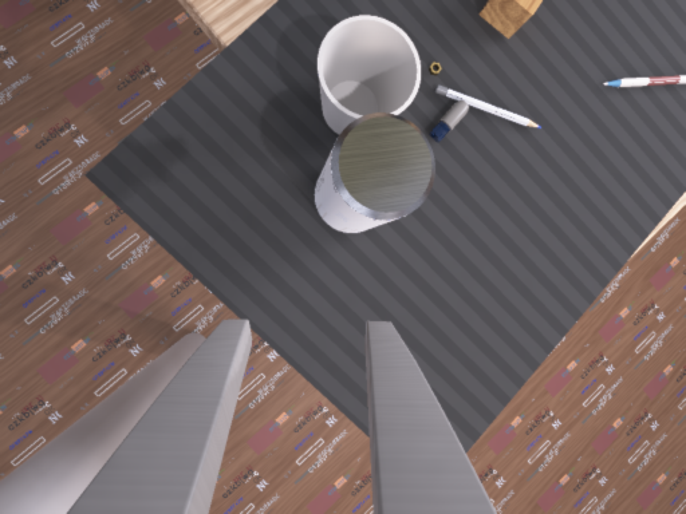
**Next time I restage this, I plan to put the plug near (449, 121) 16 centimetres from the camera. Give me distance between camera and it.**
It's about 35.5 centimetres away.

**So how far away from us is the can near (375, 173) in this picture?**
It's 23.3 centimetres away.

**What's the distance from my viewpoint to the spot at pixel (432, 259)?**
It's 36.6 centimetres away.

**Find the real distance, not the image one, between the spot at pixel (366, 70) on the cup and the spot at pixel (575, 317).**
My estimate is 31.3 centimetres.

